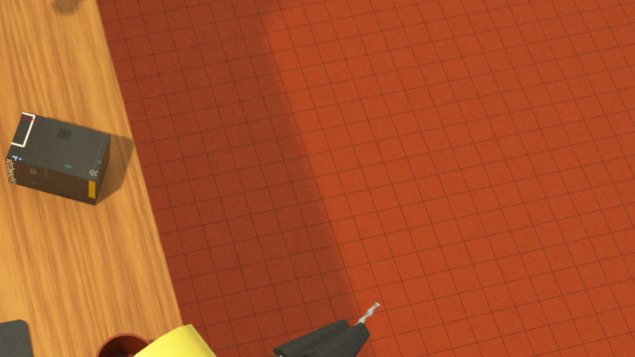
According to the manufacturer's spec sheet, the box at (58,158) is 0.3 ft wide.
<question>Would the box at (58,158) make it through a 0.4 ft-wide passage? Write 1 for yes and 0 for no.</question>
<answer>1</answer>
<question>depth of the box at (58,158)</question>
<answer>3.9 ft</answer>
